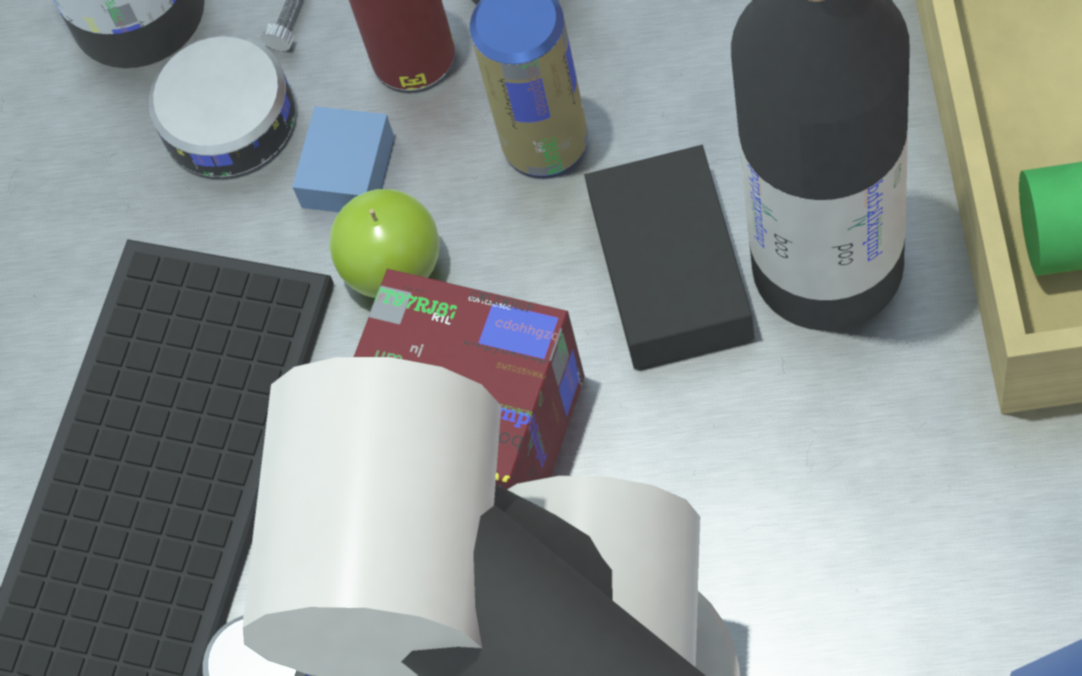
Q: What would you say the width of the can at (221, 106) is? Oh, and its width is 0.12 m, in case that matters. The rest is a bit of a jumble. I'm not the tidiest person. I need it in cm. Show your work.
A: Actual size ≈ 12.0 cm (as stated)
Answer: 12.0 cm
